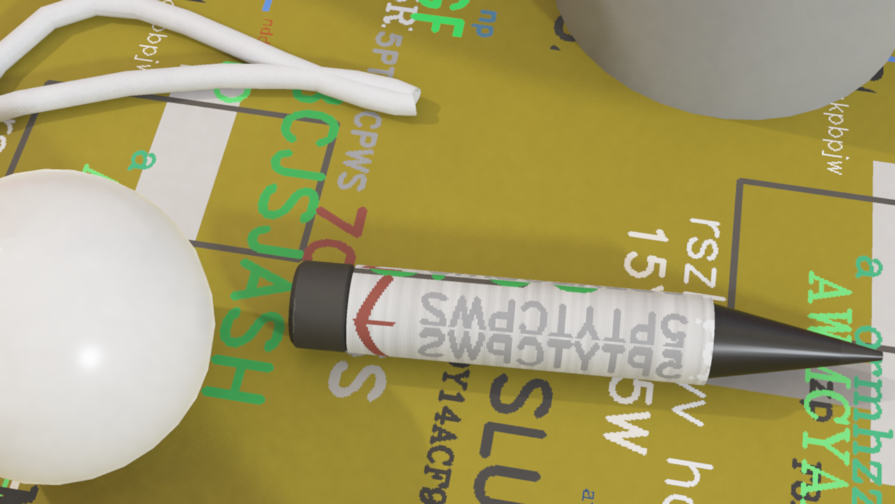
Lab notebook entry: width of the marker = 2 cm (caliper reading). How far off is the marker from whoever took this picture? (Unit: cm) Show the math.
True span = 2.0 cm (as stated)
Opposite edges: (582, 373), (590, 285)
Apparent span = sqrt((590 - 582)^2 + (373 - 285)^2) = 88 px
Focal length: about 1290 px
Distance from the camera = focal length * true span / apparent span = 1290 * 2.0 / 88 = 29.3 cm
